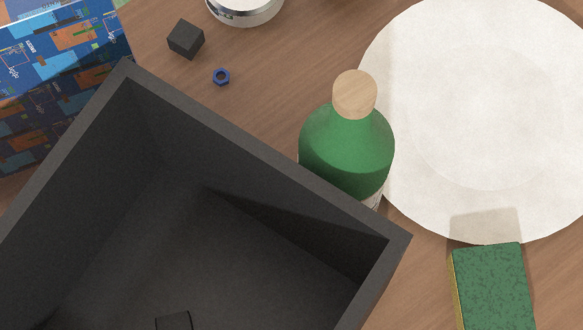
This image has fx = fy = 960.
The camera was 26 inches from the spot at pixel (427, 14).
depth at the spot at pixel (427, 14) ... 26 inches.
